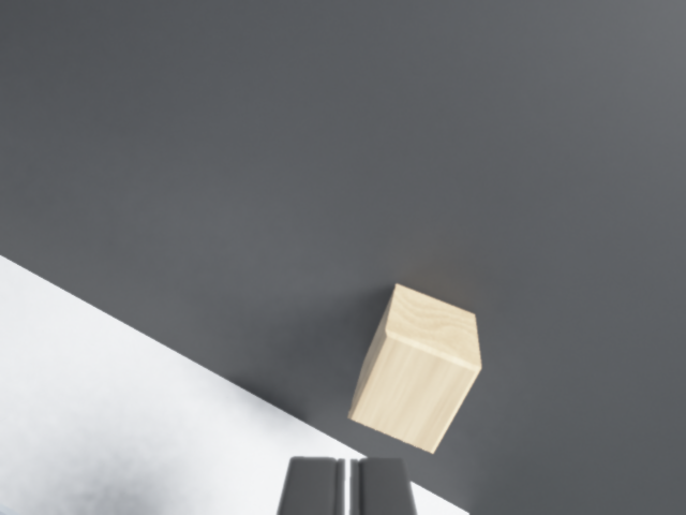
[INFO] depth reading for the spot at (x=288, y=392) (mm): 188
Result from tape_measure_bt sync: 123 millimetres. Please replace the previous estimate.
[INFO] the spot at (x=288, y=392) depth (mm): 123
